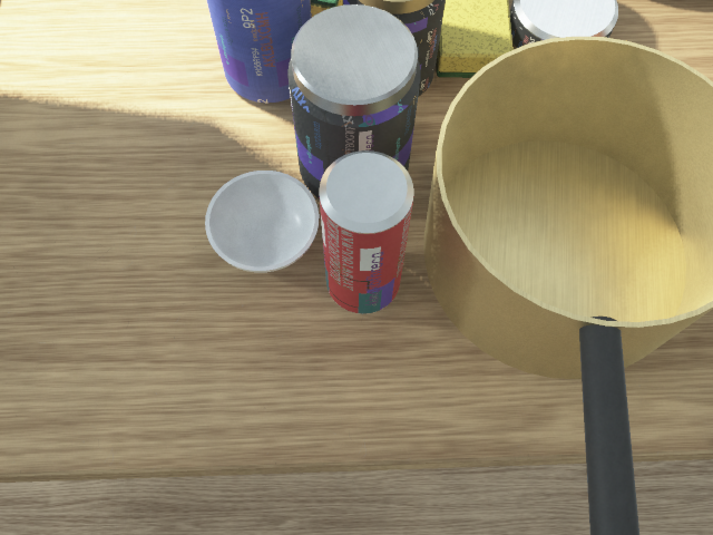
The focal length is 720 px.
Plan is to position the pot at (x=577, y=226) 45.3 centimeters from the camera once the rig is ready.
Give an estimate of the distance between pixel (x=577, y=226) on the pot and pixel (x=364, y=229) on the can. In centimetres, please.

21.6 centimeters

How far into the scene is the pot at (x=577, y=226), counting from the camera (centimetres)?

53.8 centimeters

